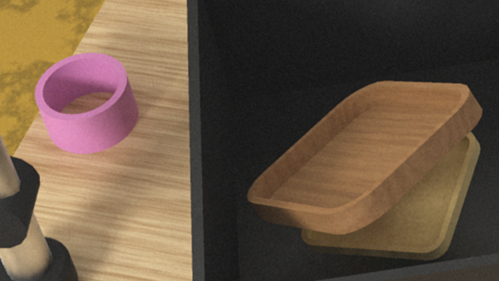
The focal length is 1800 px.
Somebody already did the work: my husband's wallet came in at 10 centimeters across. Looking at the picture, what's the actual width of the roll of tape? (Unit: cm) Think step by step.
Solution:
Distance ≈ 174.2 cm
Opposite edges: (43, 118), (131, 88)
Apparent span = √((131 - 43)² + (118 - 88)²) = 93 px
Real span = distance × apparent span / focal length = 174.2 × 93 / 1800 = 9.0 cm
